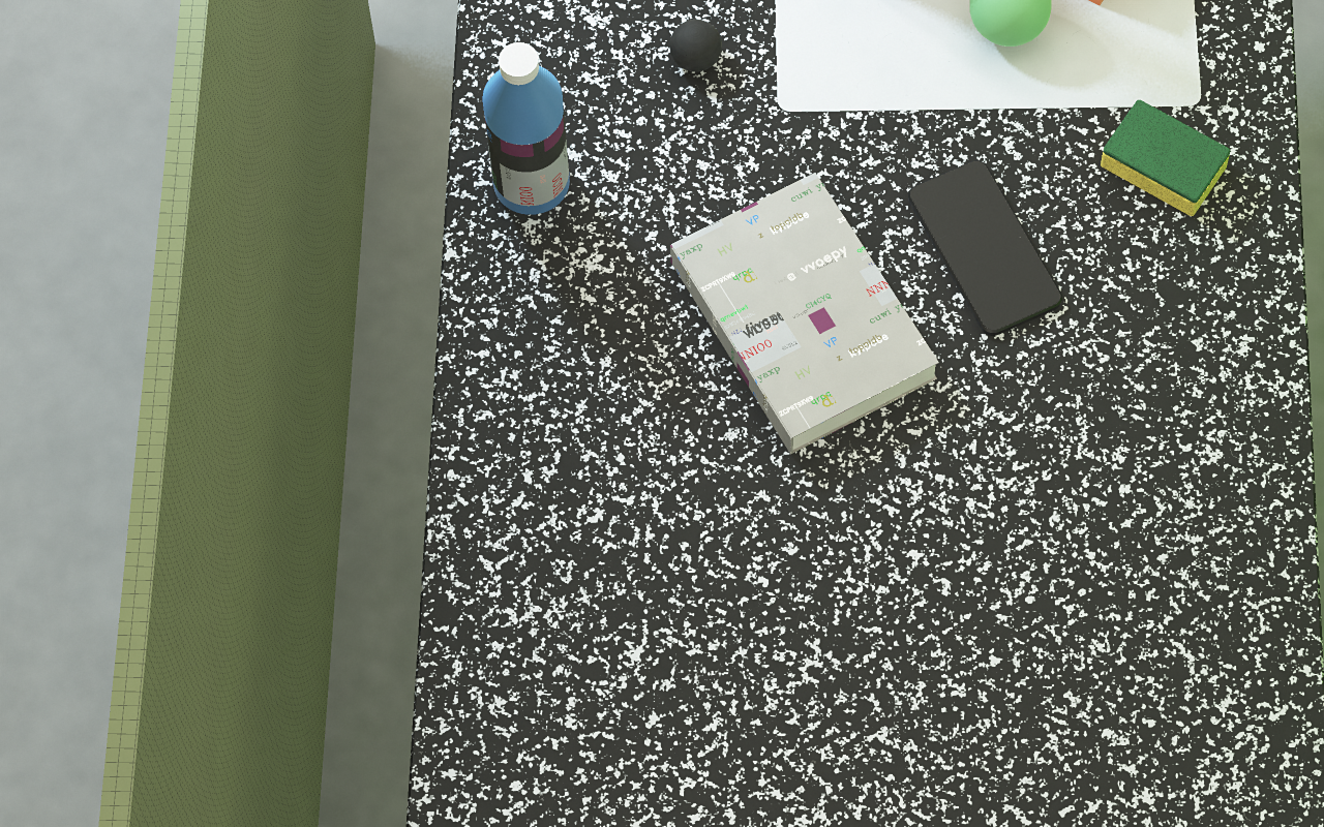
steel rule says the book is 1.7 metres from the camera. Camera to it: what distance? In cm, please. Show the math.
Depth = 170.0 cm (as stated)
Answer: 170.0 cm
